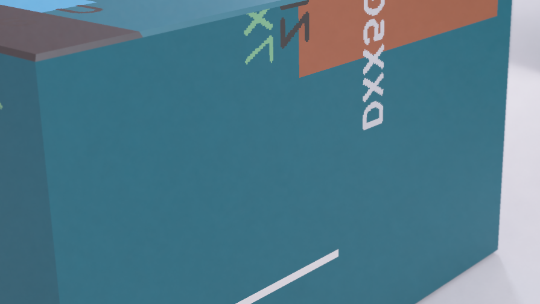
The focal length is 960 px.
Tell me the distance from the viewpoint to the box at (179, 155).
15.5cm
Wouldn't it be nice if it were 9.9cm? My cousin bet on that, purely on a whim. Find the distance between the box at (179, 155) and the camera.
15.5cm
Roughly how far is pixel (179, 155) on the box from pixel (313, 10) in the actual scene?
3.9cm
